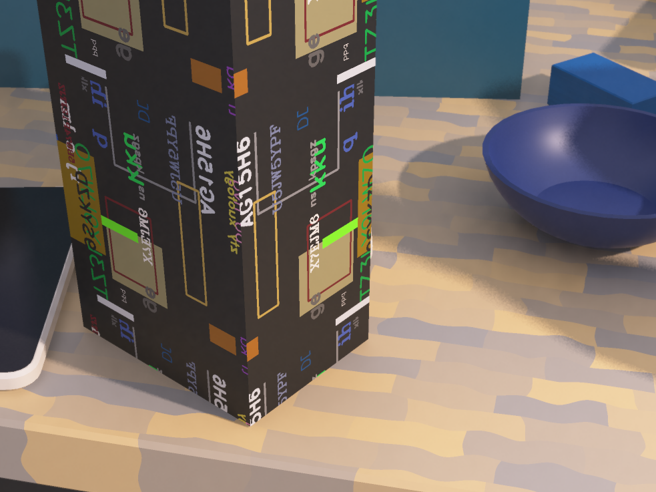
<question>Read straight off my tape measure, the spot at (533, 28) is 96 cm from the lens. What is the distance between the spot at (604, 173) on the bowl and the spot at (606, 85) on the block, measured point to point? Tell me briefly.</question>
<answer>8.9 cm</answer>
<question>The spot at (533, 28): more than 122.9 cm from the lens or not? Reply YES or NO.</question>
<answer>NO</answer>
